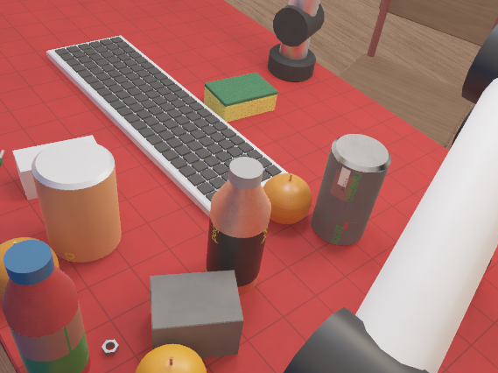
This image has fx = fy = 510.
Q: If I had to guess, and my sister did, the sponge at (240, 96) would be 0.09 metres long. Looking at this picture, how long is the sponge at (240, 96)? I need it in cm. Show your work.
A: Depth ≈ 76.9 cm
Endpoints: (206, 104), (275, 90)
Apparent span = √((275 − 206)² + (104 − 90)²) = 70 px
Physical span = depth × apparent span ÷ focal length = 76.9 × 70 ÷ 510 = 10.6 cm
